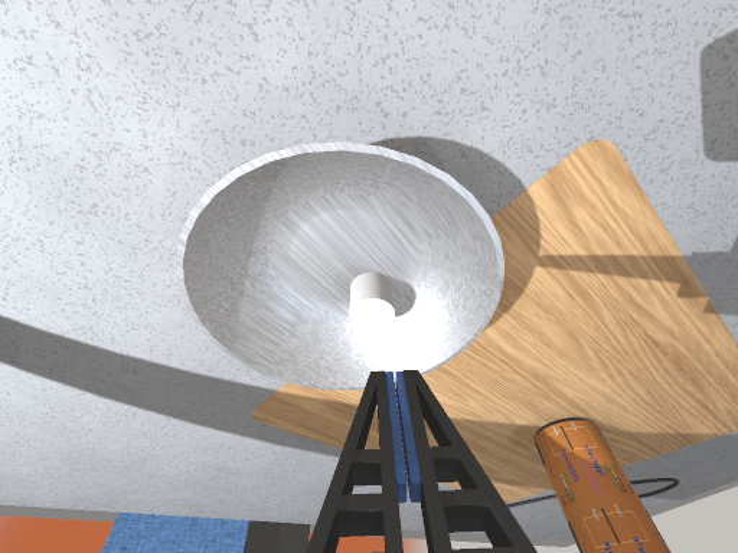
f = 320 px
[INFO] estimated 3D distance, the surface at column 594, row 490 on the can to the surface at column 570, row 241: 0.242 metres
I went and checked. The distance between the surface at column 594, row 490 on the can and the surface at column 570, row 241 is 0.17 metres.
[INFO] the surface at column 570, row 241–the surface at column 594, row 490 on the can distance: 0.17 metres
